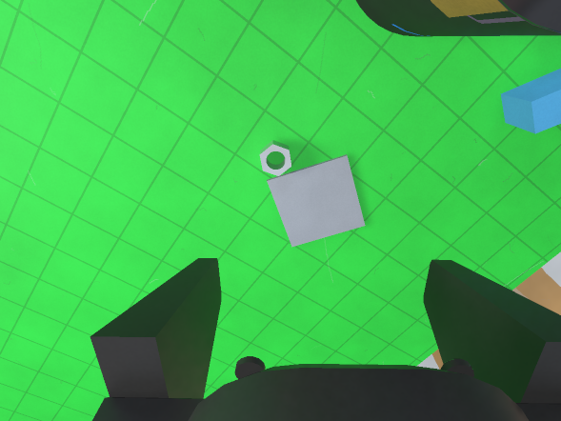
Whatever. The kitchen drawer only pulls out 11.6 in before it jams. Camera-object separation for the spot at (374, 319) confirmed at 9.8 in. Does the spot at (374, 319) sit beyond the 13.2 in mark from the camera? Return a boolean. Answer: false
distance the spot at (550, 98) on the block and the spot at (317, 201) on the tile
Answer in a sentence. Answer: The direct distance between the spot at (550, 98) on the block and the spot at (317, 201) on the tile works out to 4.8 in.
